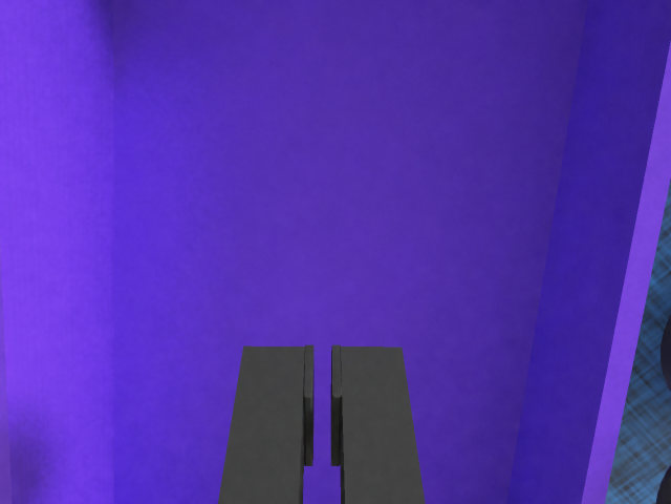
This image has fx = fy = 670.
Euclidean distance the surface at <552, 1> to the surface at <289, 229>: 11.9 centimeters
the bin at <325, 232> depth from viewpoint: 24.7 centimeters
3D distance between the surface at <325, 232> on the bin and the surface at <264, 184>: 2.8 centimeters
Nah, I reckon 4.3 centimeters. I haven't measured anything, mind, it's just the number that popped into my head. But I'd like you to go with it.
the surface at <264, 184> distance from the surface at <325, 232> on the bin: 2.8 centimeters
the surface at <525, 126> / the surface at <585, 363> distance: 8.7 centimeters
